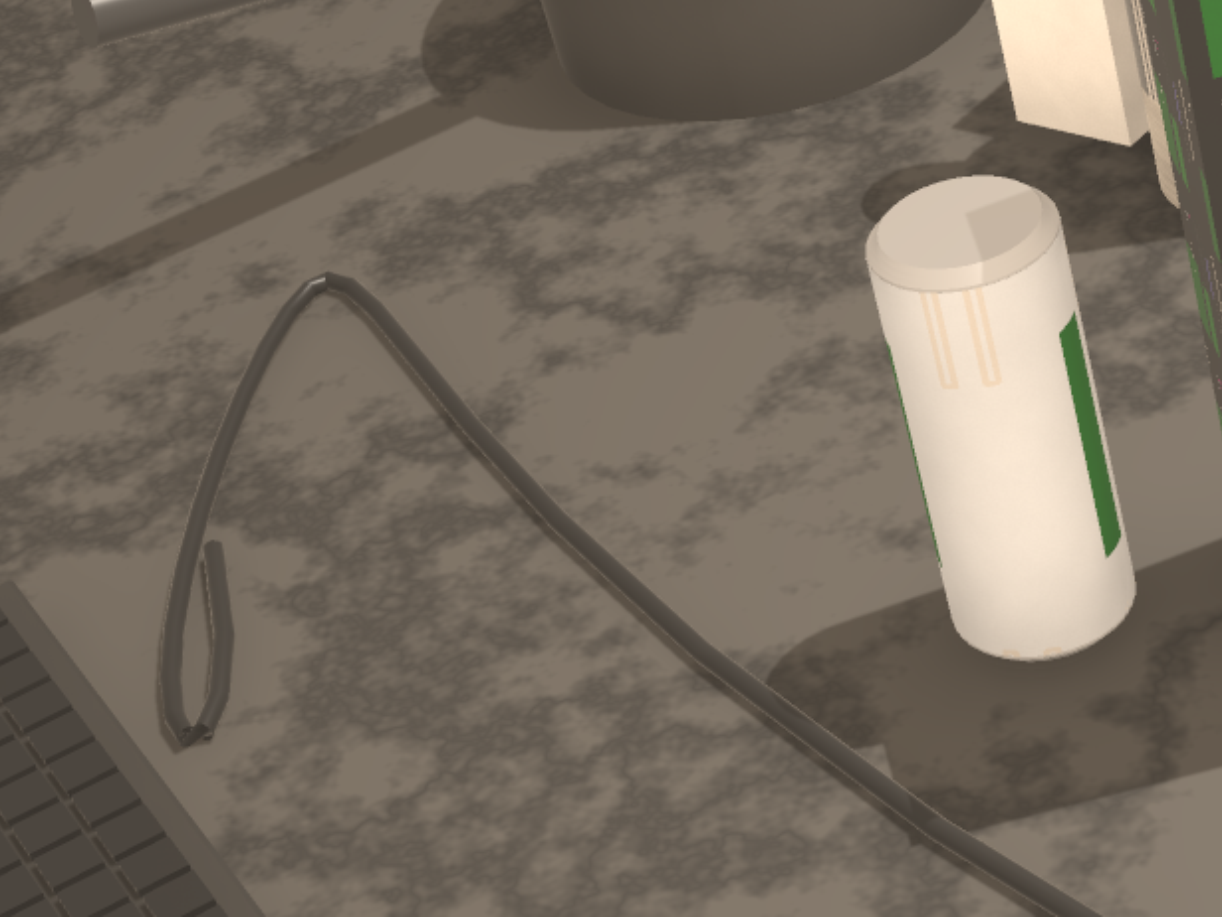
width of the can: 0.052 m
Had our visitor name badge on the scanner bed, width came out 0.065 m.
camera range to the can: 1.113 m
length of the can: 0.14 m
